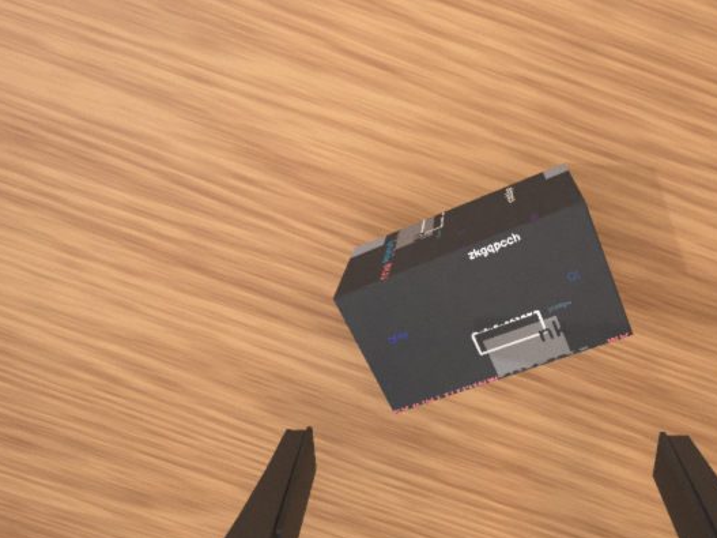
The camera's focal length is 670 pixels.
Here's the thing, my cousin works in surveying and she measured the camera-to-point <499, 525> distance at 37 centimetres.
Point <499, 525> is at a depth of 37 centimetres.
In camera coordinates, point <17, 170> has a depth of 33 centimetres.
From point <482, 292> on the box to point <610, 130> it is 9 centimetres.
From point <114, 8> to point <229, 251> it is 11 centimetres.
